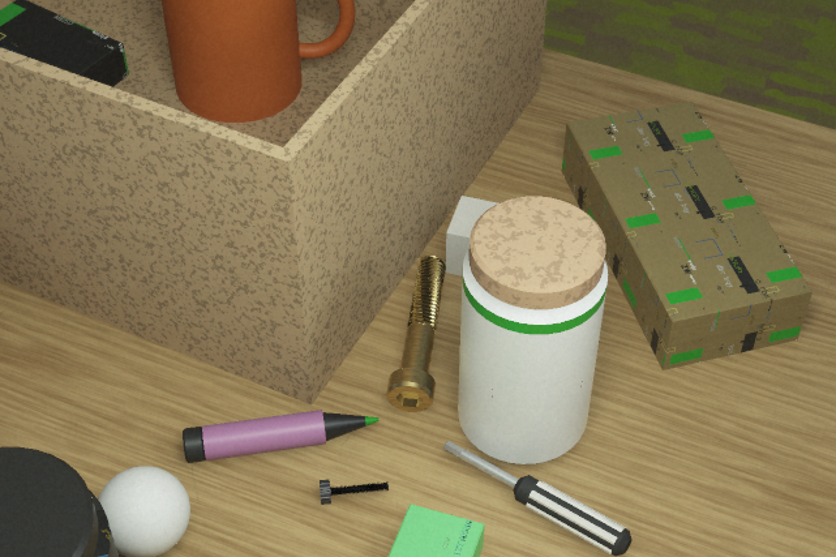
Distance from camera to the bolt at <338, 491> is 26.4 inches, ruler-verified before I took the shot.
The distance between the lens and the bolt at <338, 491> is 26.4 inches.
